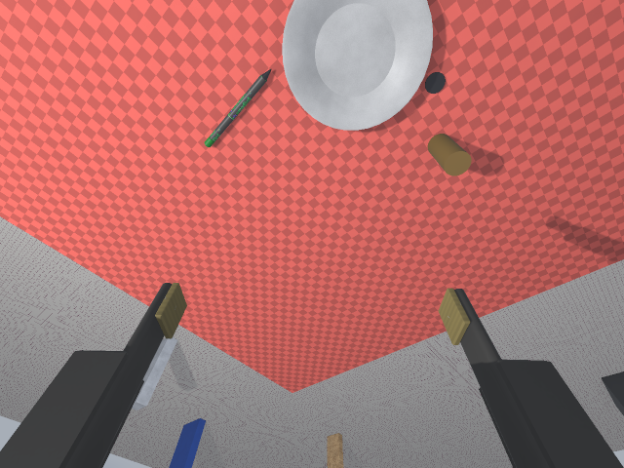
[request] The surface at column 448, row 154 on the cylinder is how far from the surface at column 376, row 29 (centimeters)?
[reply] Around 15 cm.
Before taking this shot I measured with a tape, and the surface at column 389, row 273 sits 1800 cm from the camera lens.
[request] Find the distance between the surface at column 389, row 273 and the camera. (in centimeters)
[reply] It looks closer to 50.1 cm, so I'd double-check that 1800 cm.
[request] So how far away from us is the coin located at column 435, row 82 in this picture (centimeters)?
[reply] Around 33 cm.
